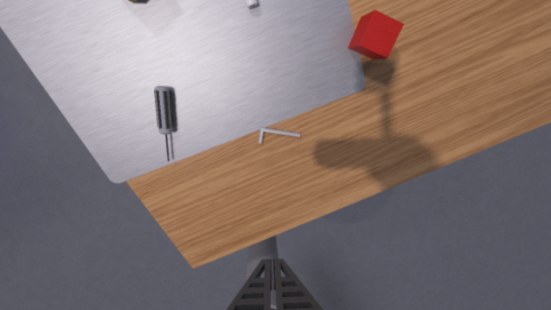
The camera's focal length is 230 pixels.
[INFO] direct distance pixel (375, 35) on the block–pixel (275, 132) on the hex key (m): 0.194
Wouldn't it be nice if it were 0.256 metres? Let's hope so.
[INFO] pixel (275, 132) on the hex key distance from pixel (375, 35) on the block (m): 0.194
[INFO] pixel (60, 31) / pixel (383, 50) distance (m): 0.438
